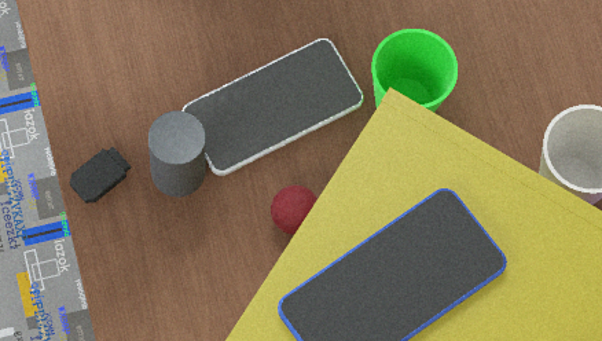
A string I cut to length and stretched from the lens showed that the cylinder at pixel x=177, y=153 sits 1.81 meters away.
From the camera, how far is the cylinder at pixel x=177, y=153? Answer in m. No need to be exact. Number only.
1.81

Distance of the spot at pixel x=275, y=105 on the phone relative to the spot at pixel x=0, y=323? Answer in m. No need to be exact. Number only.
1.28

